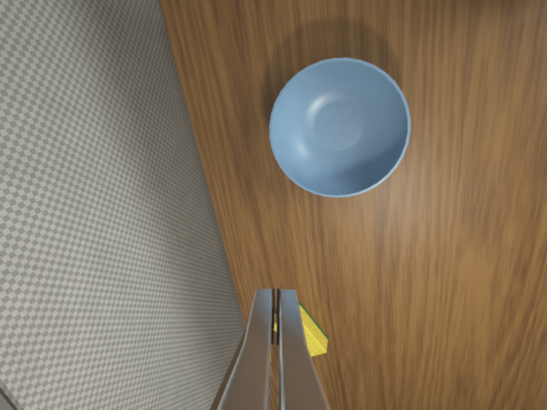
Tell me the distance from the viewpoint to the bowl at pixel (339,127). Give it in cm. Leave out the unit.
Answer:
41.1
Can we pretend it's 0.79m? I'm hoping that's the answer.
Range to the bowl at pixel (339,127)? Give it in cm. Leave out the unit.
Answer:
41.1
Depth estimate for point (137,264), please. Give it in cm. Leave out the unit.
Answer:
72.6
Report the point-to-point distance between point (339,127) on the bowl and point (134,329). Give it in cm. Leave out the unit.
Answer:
66
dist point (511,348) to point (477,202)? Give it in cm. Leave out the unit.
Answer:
28.1
